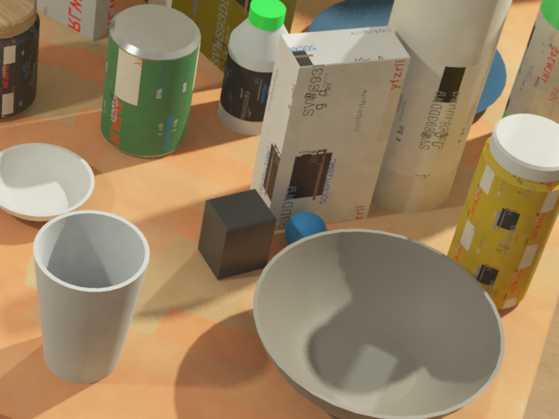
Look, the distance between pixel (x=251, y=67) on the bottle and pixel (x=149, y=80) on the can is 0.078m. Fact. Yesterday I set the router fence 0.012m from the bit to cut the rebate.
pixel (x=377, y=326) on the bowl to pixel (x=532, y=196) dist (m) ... 0.122
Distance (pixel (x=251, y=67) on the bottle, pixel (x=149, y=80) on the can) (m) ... 0.078
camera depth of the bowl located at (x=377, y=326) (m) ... 0.83
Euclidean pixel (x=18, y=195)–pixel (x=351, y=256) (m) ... 0.213
